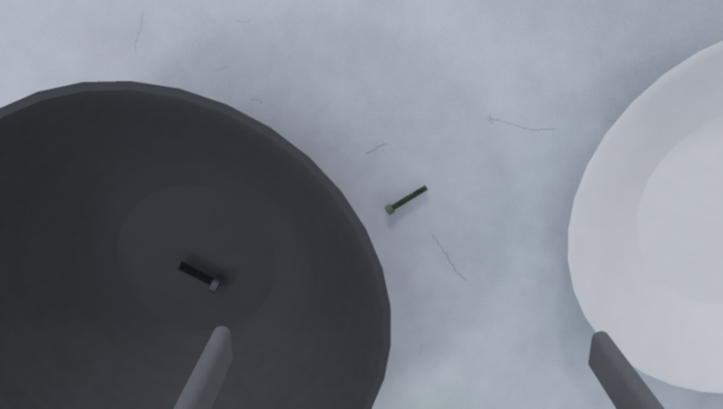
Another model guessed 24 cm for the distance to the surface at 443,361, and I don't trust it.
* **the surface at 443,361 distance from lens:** 28.9 cm
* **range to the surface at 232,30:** 23.8 cm
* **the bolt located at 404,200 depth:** 25.6 cm
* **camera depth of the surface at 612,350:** 13.2 cm
